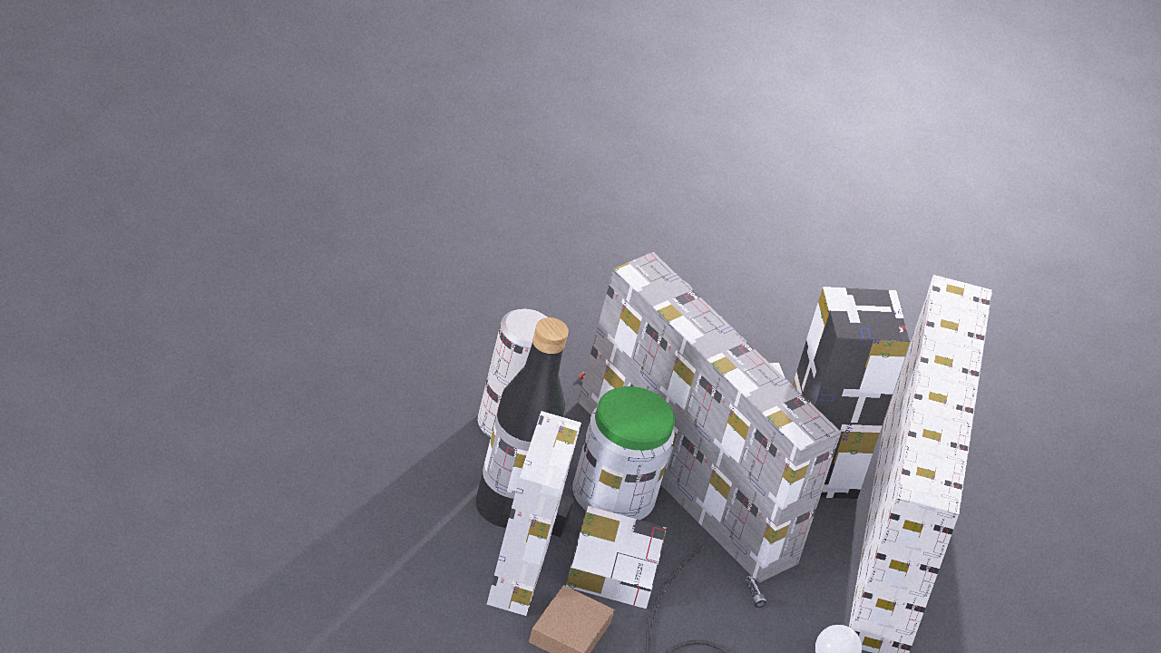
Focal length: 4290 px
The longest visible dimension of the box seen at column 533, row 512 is 19 cm.
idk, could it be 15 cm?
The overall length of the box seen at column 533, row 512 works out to 19 cm.
